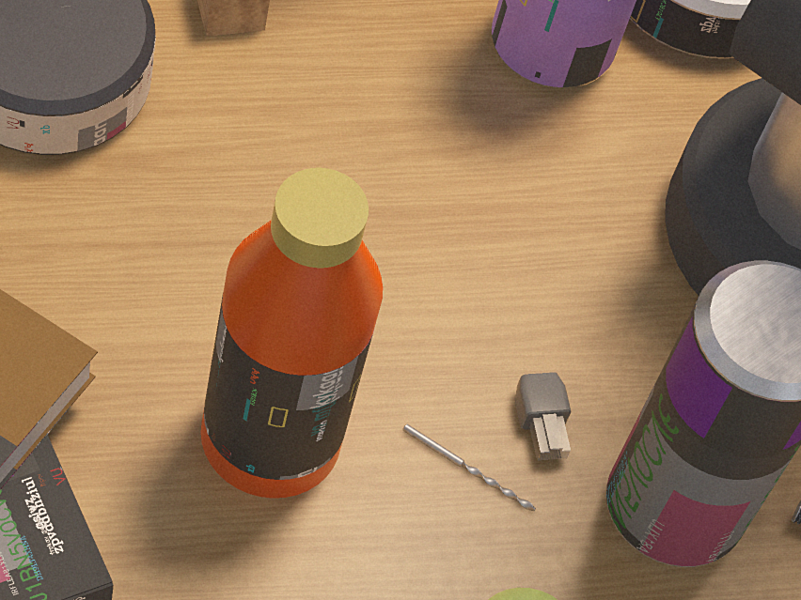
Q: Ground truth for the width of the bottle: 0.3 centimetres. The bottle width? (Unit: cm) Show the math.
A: 0.3 centimetres can't be right, so I'll go by the picture.
Depth: about 77.7 cm
Opposite edges: (219, 313), (367, 352)
Apparent span = sqrt((367 - 219)^2 + (352 - 313)^2) = 153 px
Focal length: about 2310 px
Real span = depth * apparent span / focal length = 77.7 * 153 / 2310 = 5.1 cm
